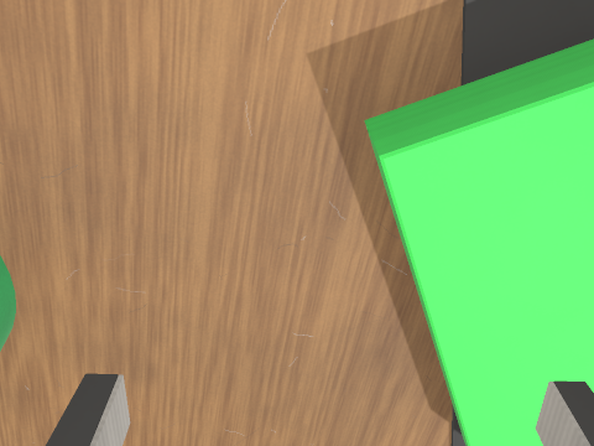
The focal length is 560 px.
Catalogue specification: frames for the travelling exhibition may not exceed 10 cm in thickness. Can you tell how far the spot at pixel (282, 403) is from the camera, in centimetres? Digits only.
22.1

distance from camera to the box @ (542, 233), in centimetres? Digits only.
15.1

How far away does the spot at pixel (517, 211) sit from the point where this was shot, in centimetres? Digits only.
14.7

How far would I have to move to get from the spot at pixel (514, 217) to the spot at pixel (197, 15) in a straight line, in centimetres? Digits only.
9.6

